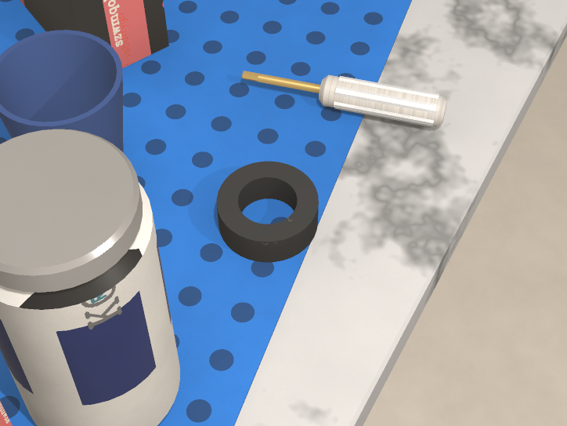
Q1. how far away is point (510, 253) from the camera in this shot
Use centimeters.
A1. ~132.8cm.

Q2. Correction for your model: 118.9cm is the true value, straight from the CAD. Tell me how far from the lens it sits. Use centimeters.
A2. 118.9cm.

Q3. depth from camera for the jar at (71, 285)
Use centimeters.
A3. ~32.9cm.

